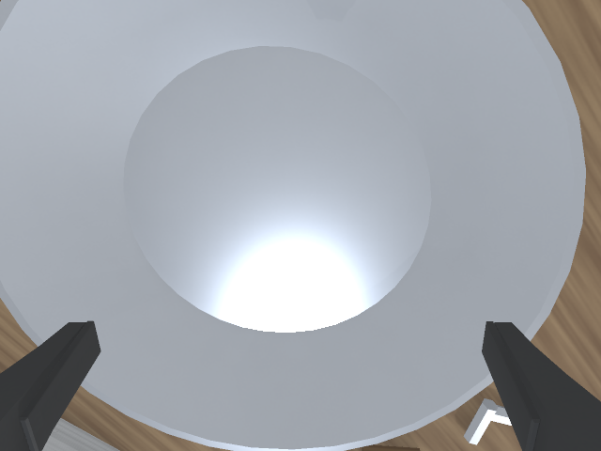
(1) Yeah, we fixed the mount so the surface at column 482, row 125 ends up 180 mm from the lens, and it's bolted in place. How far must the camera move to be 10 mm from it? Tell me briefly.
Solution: That would be 170 mm.
